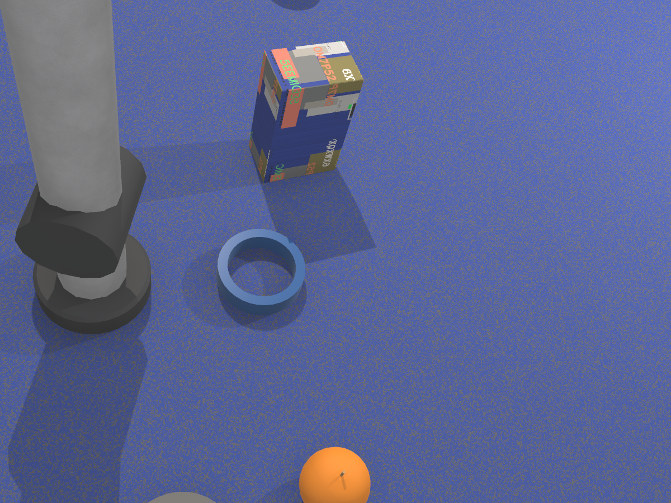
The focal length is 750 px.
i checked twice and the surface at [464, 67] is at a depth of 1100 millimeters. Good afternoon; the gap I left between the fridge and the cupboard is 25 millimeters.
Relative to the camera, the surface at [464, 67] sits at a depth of 1100 millimeters.
